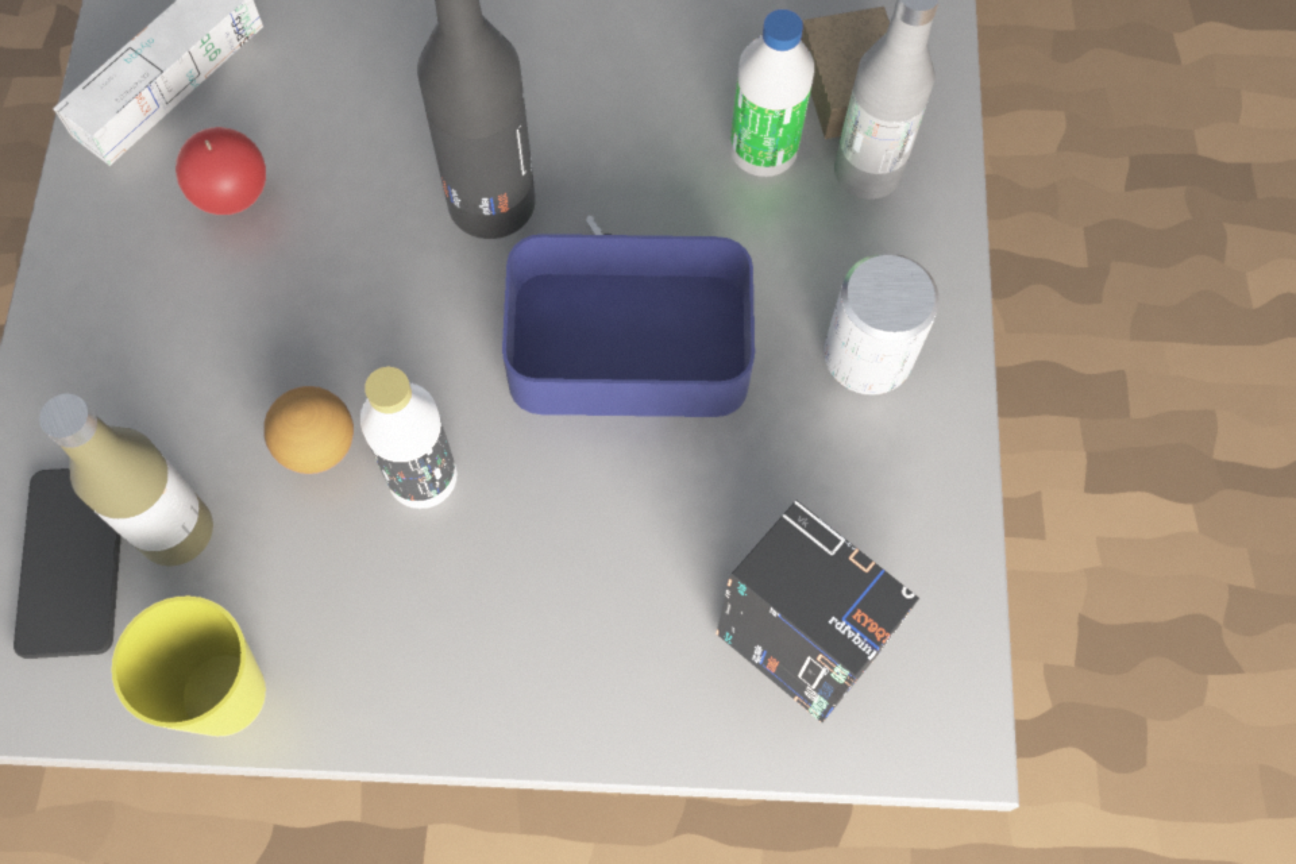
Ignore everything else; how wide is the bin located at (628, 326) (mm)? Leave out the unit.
203
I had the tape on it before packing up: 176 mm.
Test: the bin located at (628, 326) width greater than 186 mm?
No.
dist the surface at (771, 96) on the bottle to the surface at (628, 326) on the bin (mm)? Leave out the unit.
189
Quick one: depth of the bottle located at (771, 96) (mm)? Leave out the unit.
963
